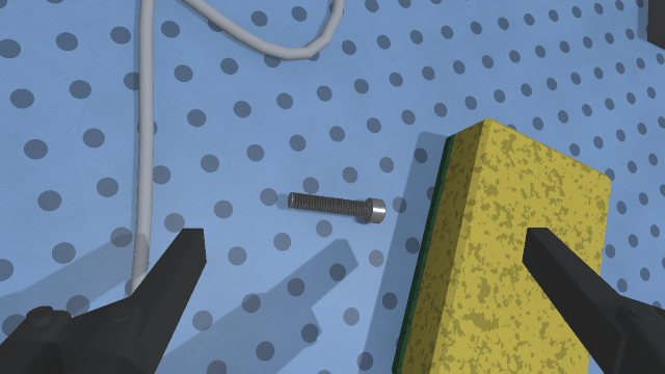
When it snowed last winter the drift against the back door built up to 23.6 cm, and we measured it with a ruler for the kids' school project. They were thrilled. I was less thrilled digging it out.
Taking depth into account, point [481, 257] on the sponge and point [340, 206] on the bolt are 5.3 cm apart.
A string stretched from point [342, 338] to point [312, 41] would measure 11.4 cm.
